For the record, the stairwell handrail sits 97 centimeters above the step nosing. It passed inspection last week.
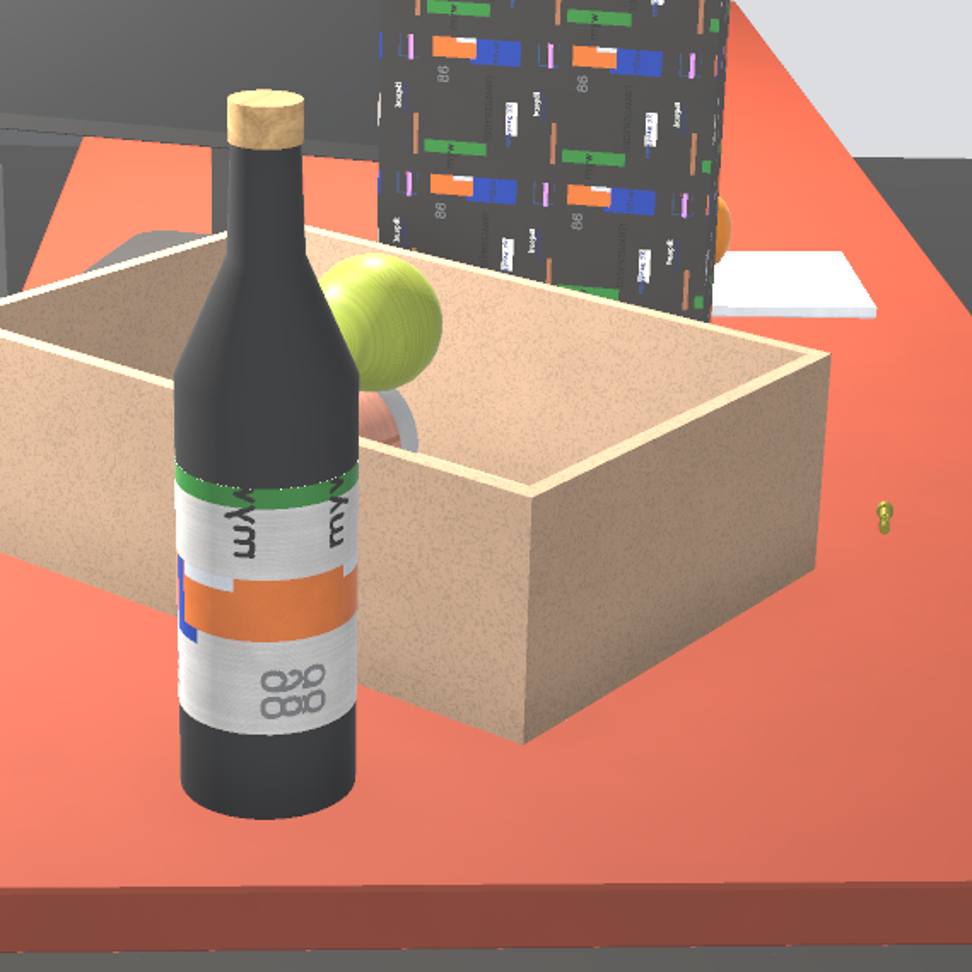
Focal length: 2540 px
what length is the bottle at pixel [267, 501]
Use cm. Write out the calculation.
Depth ≈ 103.3 cm
Edges: (265, 91), (265, 819)
Size in pixels = 819 - 91 = 728 px
Physical size = depth × size in pixels / focal length = 103.3 × 728 / 2540 = 29.6 cm
